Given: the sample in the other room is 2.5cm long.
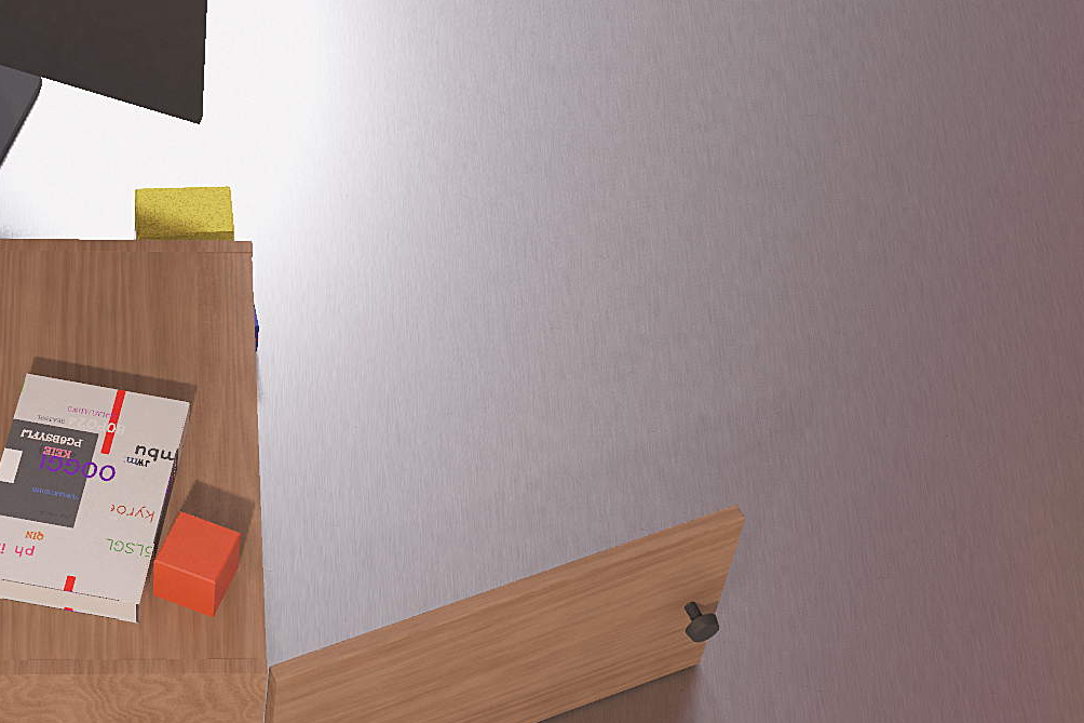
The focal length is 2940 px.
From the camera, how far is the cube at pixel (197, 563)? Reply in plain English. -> The camera is 214cm from the cube at pixel (197, 563).
